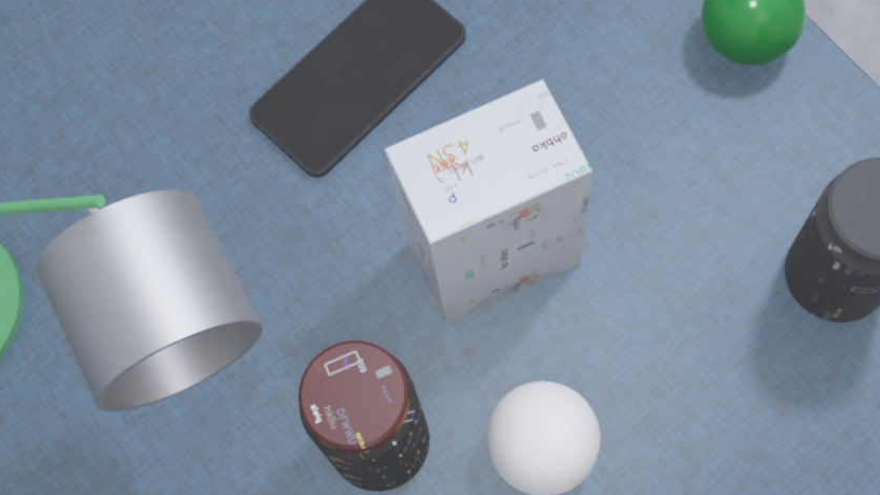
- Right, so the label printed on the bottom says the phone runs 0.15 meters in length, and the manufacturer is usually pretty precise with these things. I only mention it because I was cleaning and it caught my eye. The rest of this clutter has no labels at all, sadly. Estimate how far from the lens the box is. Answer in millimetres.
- 714 millimetres from the camera.
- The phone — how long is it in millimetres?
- 150 millimetres end to end.
